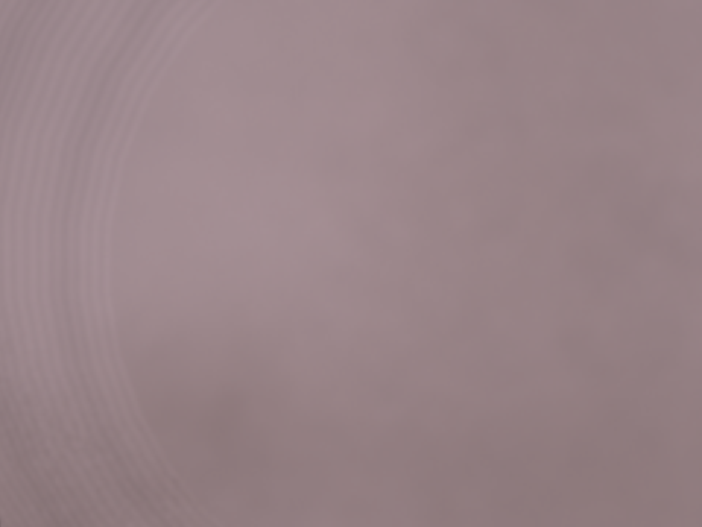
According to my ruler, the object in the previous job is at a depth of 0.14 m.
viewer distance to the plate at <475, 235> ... 0.166 m
